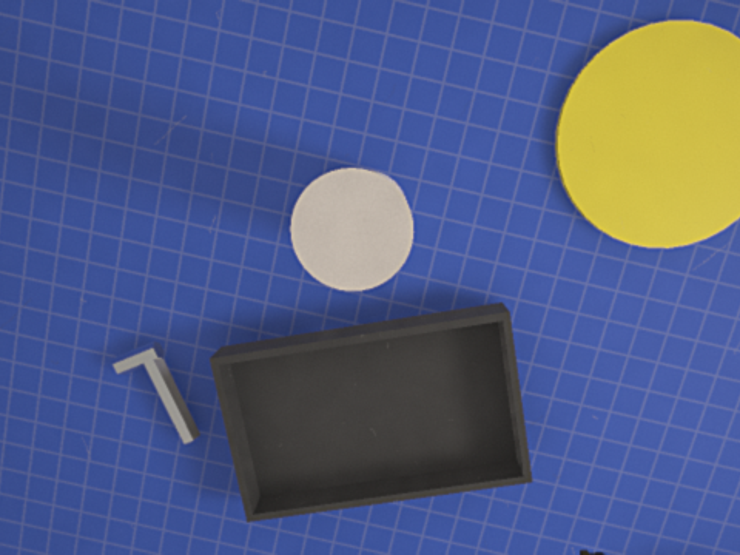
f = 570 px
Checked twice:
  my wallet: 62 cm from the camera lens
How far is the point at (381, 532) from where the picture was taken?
That's 27.6 cm.
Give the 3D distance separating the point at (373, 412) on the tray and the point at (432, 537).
roughly 7 cm
